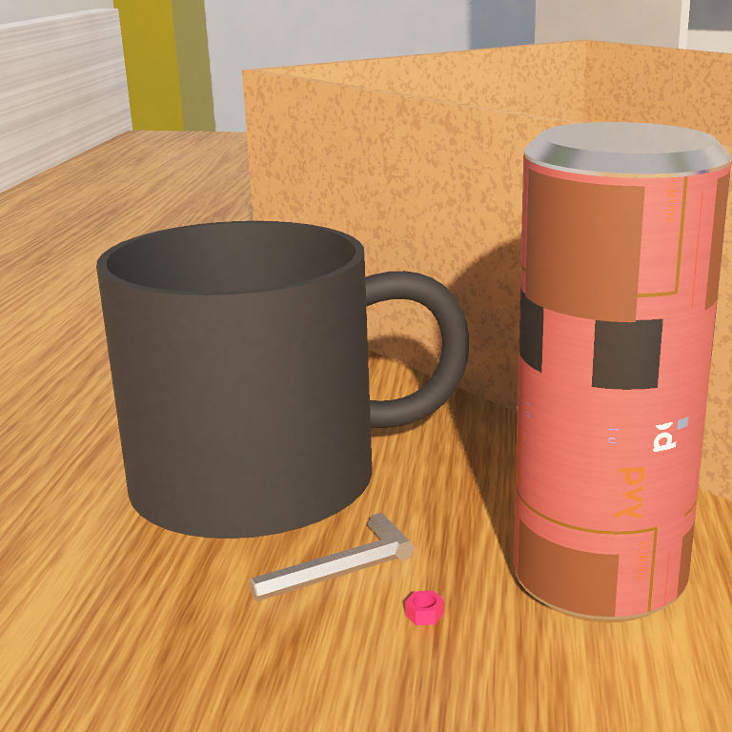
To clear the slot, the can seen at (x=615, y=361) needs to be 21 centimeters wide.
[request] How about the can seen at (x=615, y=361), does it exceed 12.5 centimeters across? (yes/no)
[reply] No.
